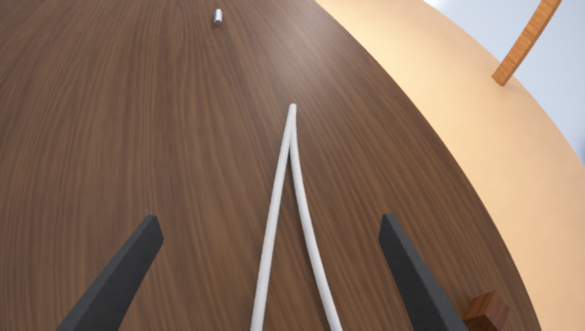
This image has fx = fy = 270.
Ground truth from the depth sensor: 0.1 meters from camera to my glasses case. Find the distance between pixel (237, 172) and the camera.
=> 0.179 meters
